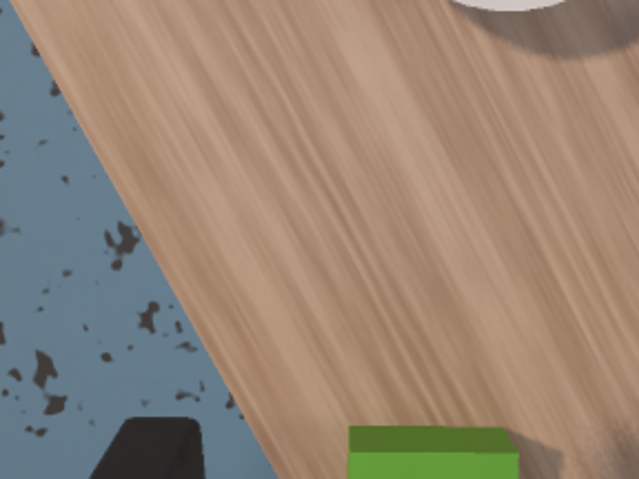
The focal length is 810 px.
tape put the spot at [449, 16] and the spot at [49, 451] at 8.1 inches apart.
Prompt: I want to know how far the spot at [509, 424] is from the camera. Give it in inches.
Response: The camera is separated from the spot at [509, 424] by 11.6 inches.

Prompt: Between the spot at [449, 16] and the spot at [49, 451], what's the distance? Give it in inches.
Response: Going straight from the spot at [449, 16] to the spot at [49, 451] covers 8.1 inches.

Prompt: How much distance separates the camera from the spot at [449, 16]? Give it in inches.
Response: Seen from the camera, the spot at [449, 16] lies at a depth of 11 inches.

